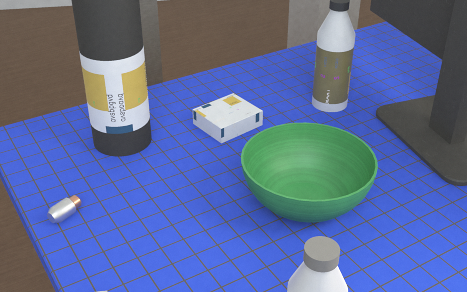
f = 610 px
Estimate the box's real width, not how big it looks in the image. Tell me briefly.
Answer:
The width of the box is 9.4 cm.
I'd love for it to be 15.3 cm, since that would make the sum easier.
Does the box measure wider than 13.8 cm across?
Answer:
no
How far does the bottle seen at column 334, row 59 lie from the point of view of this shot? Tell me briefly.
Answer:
In camera coordinates, the bottle seen at column 334, row 59 has a depth of 95 cm.
